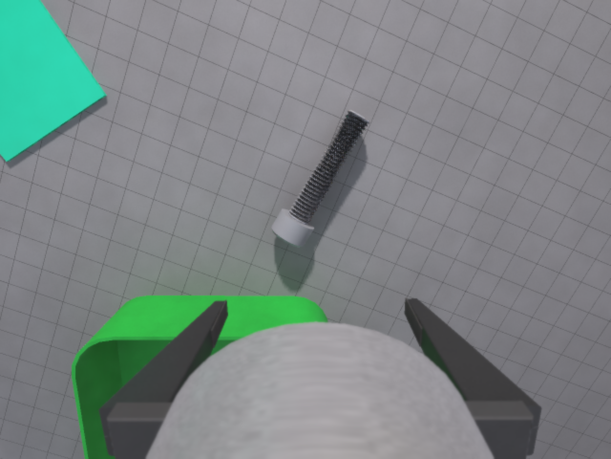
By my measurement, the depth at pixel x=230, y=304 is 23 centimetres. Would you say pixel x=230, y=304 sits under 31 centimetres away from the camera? yep
